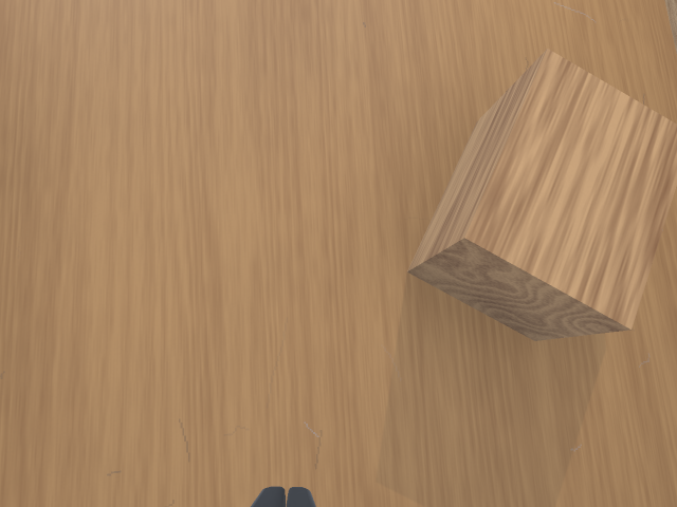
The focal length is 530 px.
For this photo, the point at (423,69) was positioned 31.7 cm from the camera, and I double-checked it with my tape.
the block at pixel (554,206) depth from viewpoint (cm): 22.7
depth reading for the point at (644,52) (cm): 35.4
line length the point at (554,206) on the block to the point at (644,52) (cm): 20.4
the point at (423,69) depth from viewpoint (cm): 31.7
